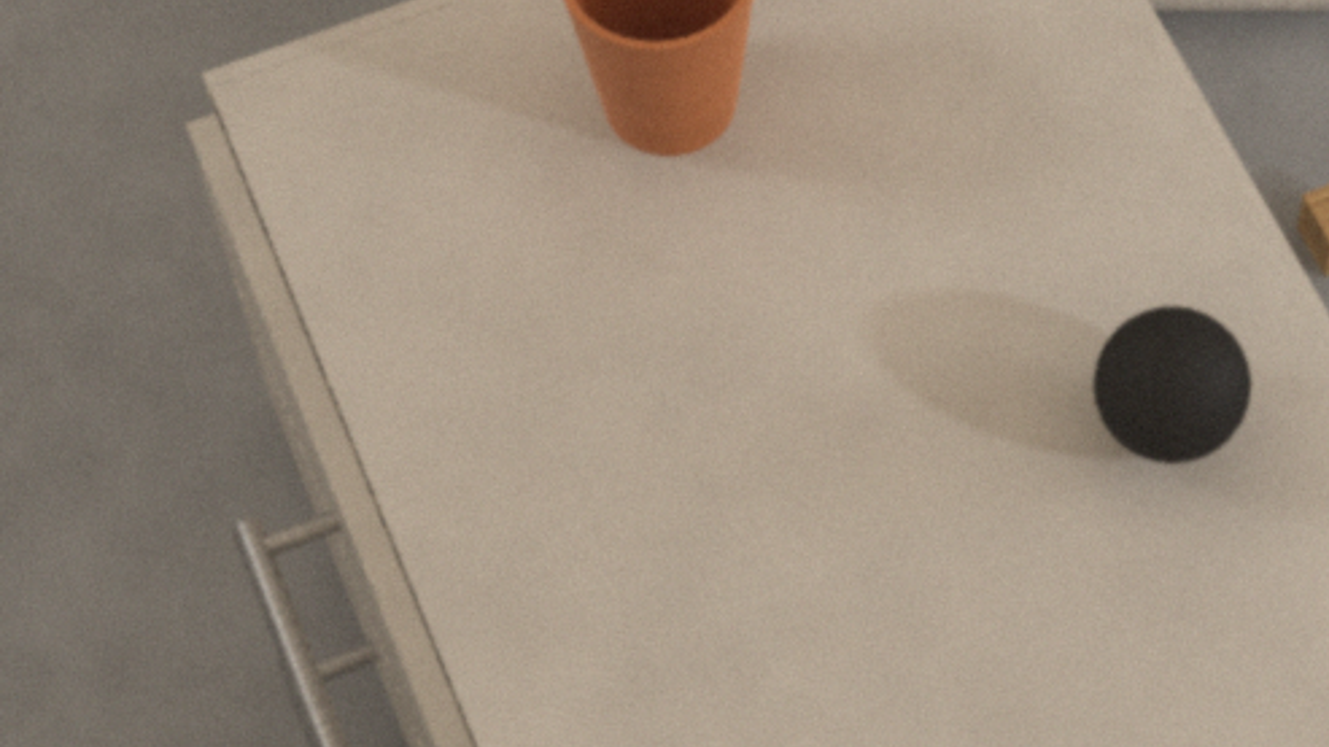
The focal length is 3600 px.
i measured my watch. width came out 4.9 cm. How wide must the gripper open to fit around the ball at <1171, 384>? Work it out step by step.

Distance ≈ 116.9 cm
Edge pixels: (1117, 330), (1227, 440)
Size in pixels = √((1227 − 1117)² + (440 − 330)²) = 156 px
True size = distance × size in pixels / focal length = 116.9 × 156 / 3600 = 5.1 cm
